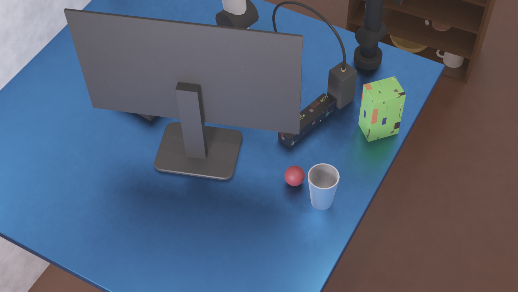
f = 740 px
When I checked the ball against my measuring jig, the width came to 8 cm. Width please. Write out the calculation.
Real size = 8.0 cm (from the question)
No estimate is needed, so the answer is 8.0 cm.
